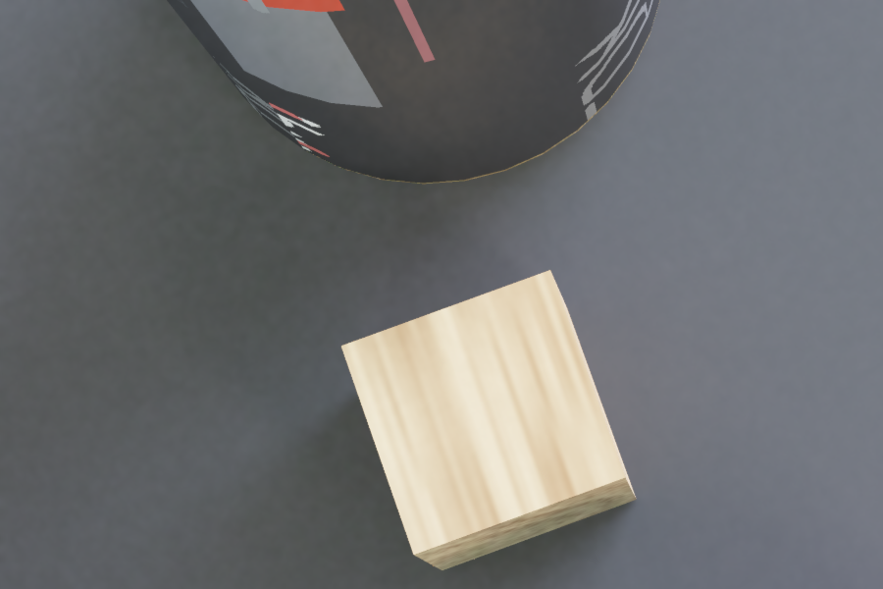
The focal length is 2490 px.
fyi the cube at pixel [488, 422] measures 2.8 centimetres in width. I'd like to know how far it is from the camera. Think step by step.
Actual size ≈ 2.8 cm, as given
Edge pixels: (382, 461), (594, 384)
Size in pixels = √((594 - 382)² + (461 - 384)²) = 226 px
Distance from the camera = focal length × actual size / size in pixels = 2490 × 2.8 / 226 = 30.8 cm
